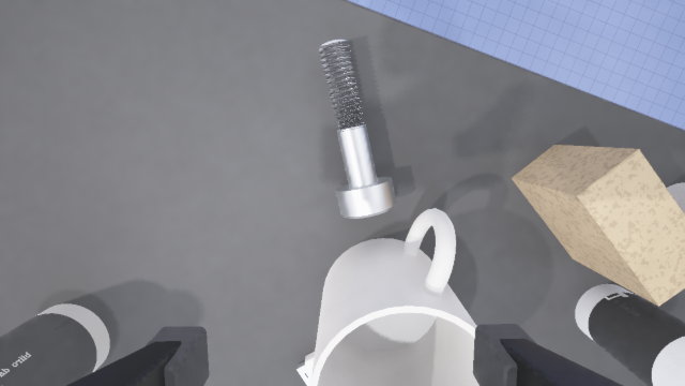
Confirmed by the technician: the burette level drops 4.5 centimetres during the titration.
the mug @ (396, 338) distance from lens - 27.6 centimetres
